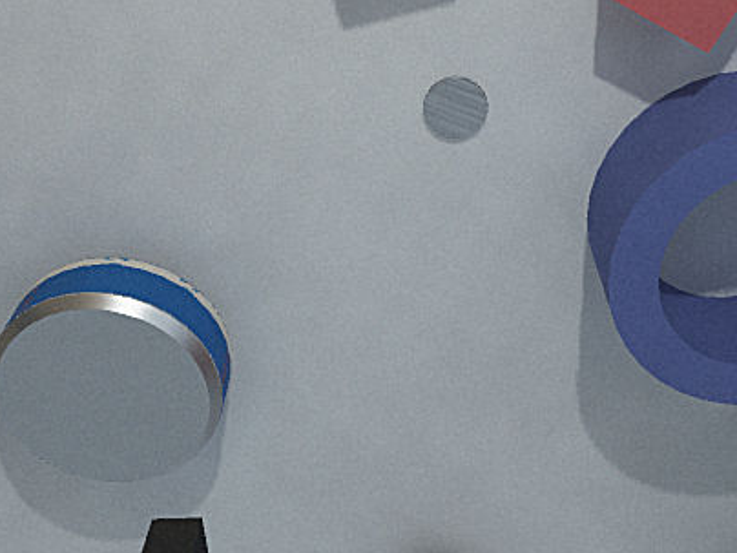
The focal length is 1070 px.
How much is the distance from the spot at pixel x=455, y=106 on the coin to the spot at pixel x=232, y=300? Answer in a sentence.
It's about 11.7cm.
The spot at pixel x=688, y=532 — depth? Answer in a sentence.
I'd say 47.2cm.
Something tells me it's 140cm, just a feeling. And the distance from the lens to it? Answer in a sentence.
Its depth is about 47.2cm.
